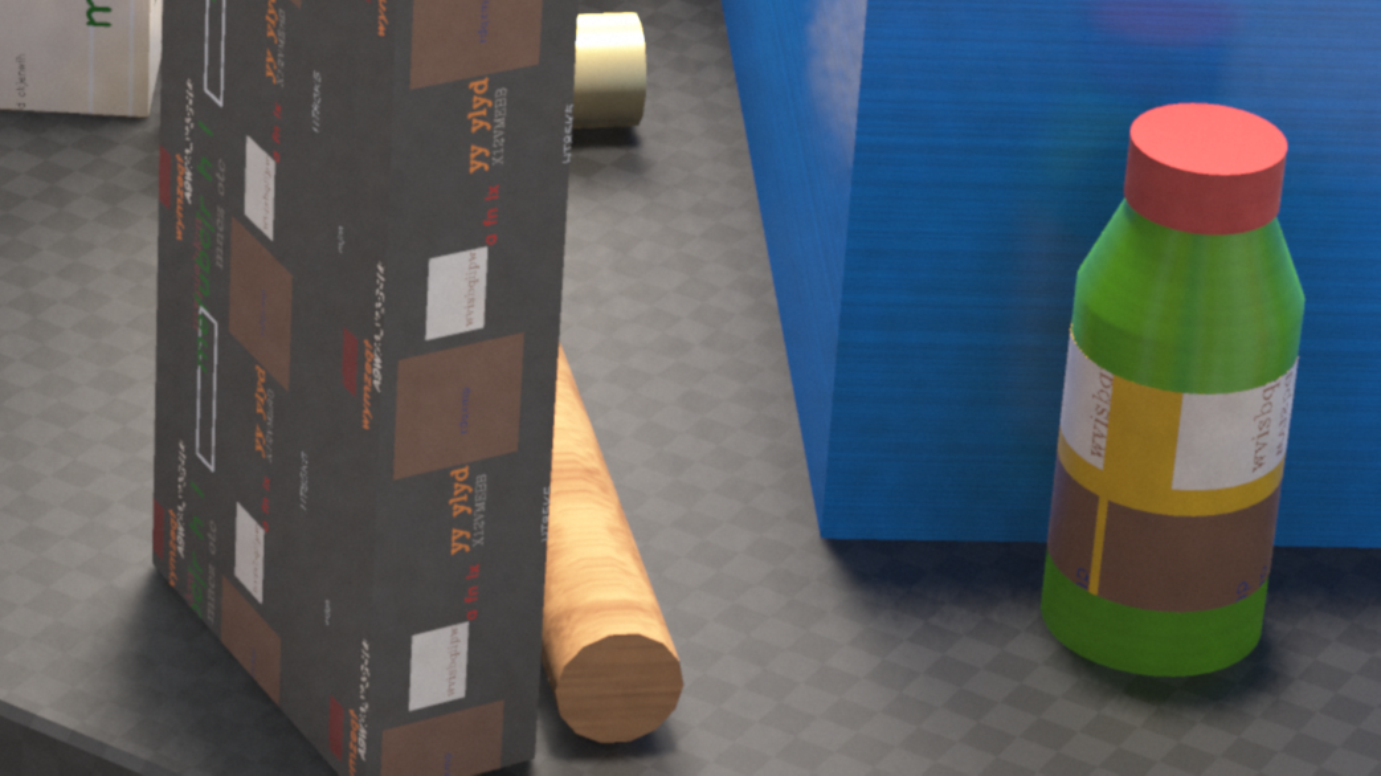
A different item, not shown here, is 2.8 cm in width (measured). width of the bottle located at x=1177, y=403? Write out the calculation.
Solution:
Distance from the camera ~ 103.6 cm
Opposite edges: (1066, 376), (1291, 403)
Apparent size = sqrt((1291 - 1066)**2 + (403 - 376)**2) = 227 px
Focal length ~ 5320 px
Actual size = distance from the camera * apparent size / focal length = 103.6 * 227 / 5320 = 4.4 cm
